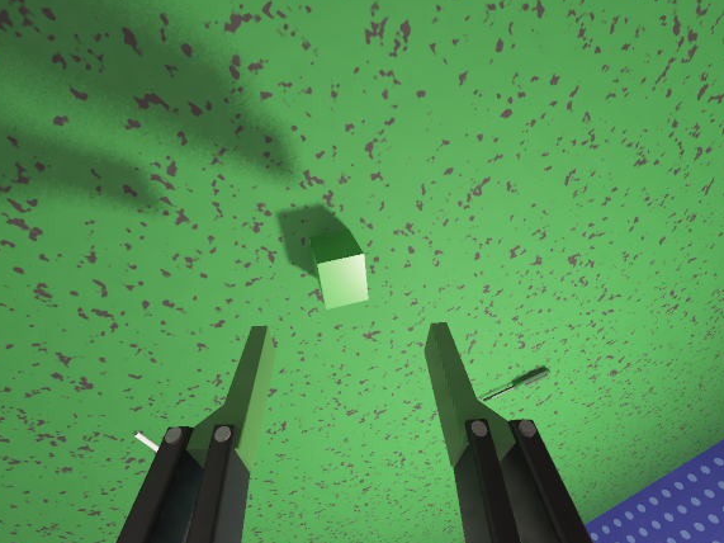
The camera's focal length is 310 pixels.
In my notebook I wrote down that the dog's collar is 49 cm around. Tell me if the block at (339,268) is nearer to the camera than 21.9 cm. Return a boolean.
True
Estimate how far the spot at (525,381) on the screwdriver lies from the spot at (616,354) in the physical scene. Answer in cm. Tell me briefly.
About 14.2 cm.
